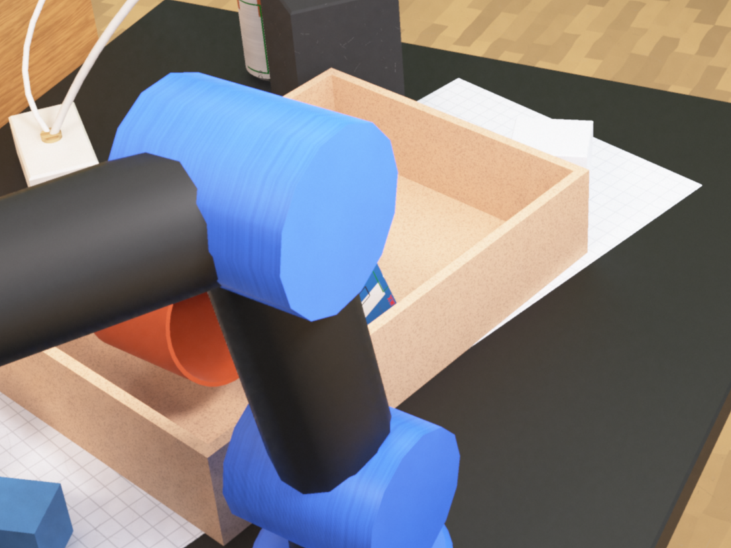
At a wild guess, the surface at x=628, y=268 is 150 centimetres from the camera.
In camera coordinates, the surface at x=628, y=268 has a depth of 111.3 centimetres.
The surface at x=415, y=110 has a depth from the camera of 117.6 centimetres.
